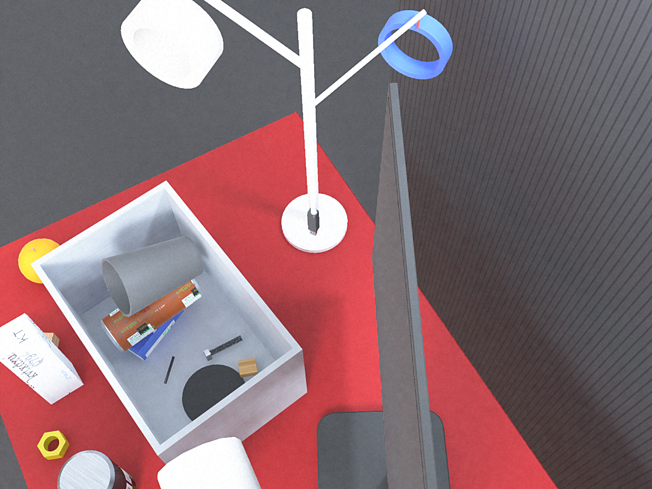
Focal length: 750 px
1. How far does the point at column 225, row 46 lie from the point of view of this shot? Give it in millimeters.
2161 mm.
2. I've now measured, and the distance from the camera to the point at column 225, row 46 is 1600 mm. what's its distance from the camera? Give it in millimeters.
1600 mm.
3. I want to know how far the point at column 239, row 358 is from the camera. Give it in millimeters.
784 mm.
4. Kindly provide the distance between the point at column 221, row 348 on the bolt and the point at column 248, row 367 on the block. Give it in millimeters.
37 mm.
